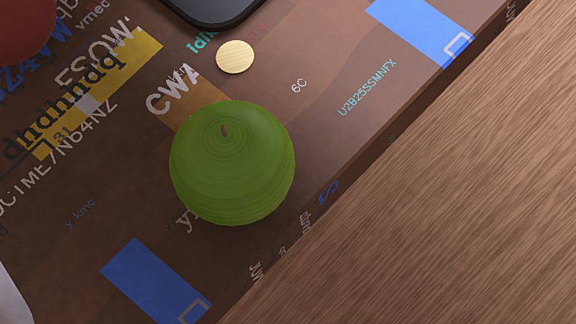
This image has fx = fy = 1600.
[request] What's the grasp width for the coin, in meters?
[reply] 0.024 m
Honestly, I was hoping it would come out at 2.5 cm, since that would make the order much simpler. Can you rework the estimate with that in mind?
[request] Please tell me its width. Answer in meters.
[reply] 0.024 m
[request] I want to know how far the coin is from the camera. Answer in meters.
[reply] 1.01 m
